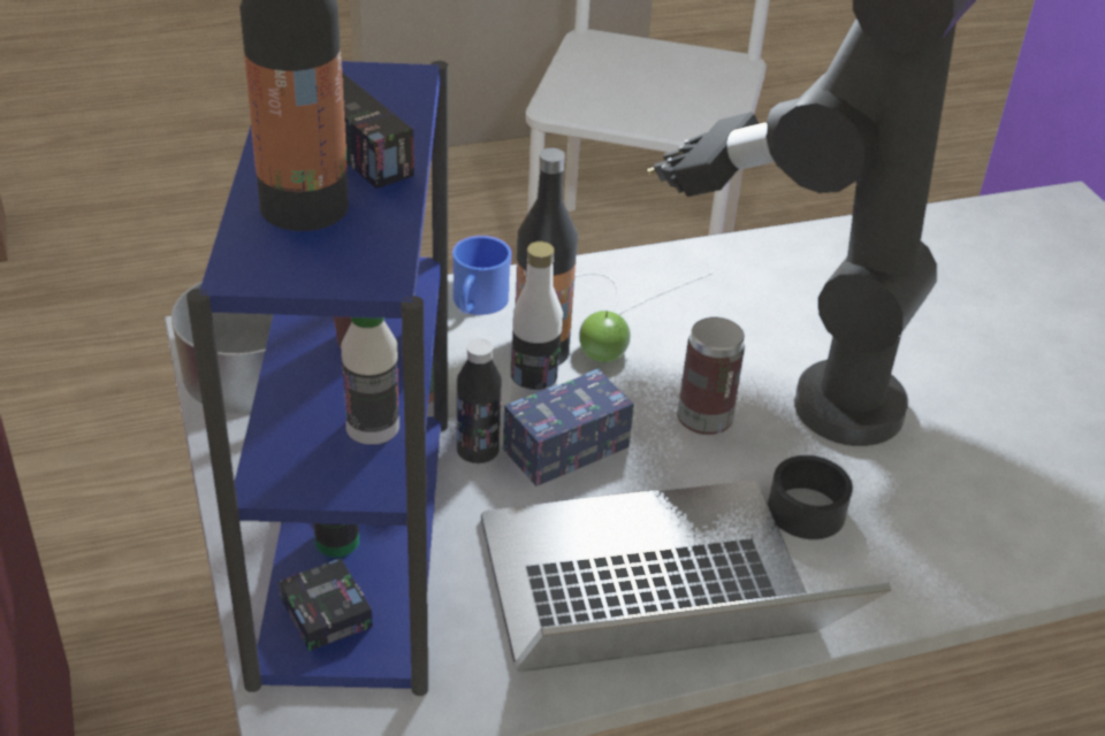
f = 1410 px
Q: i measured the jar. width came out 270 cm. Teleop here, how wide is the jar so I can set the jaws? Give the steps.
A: 270 cm can't be right, so I'll go by the picture.
Depth ≈ 170.3 cm
Edges: (683, 370), (739, 380)
Apparent span = √((739 − 683)² + (380 − 370)²) = 57 px
Real span = depth × apparent span / focal length = 170.3 × 57 / 1410 = 6.9 cm
